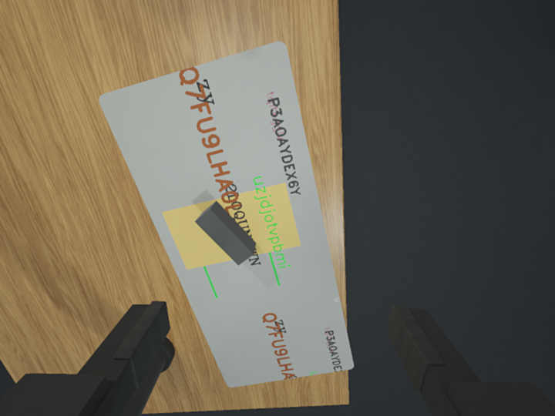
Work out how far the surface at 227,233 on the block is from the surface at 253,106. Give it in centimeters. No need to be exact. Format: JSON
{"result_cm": 17}
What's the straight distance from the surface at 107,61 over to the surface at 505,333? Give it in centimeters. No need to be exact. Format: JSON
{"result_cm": 231}
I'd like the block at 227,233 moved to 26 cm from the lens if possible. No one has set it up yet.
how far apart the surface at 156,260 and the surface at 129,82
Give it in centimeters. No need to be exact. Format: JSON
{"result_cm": 26}
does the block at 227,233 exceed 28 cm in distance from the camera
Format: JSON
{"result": true}
